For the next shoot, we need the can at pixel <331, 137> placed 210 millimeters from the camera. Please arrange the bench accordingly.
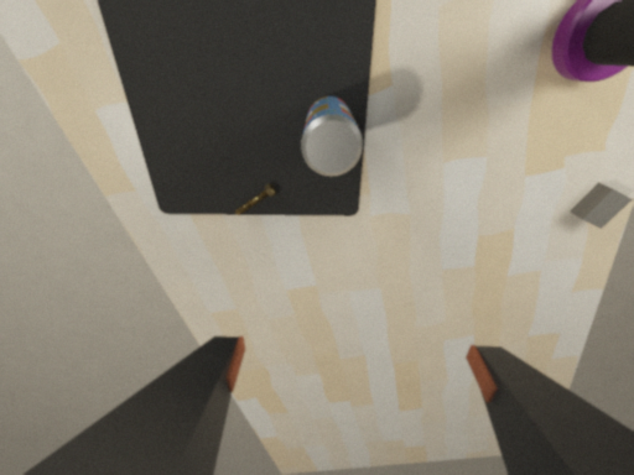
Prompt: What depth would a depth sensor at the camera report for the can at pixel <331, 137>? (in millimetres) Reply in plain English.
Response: The distance from the camera to the can at pixel <331, 137> is 254 millimeters.

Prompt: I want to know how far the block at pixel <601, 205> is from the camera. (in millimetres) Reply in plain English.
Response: The distance between the lens and the block at pixel <601, 205> is 404 millimeters.

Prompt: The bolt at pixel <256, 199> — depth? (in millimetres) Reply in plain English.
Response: The camera is separated from the bolt at pixel <256, 199> by 419 millimeters.

